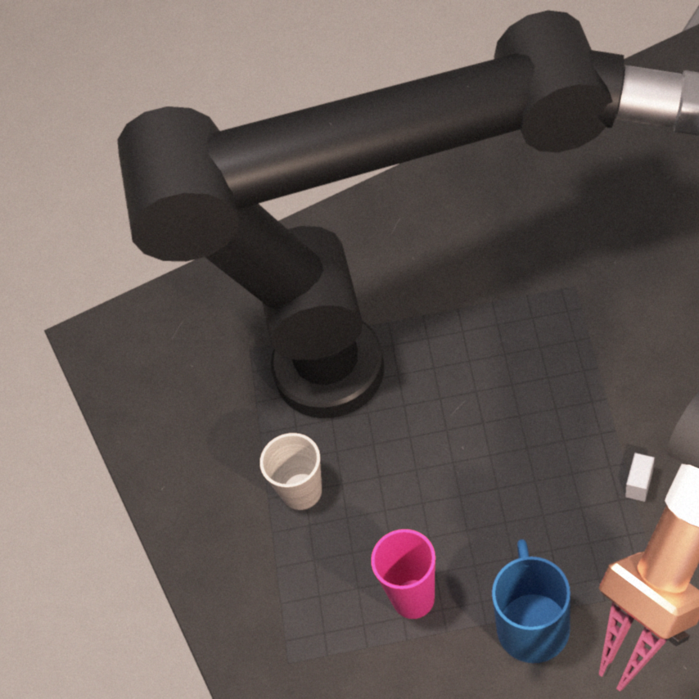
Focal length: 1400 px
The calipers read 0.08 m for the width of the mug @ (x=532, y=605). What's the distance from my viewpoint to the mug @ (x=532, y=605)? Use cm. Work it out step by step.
Real span = 8.0 cm (given)
Edges: (493, 601), (570, 601)
Span in the image = 570 - 493 = 77 px
Depth = focal length · real span / span in the image = 1400 · 8.0 / 77 = 145.5 cm
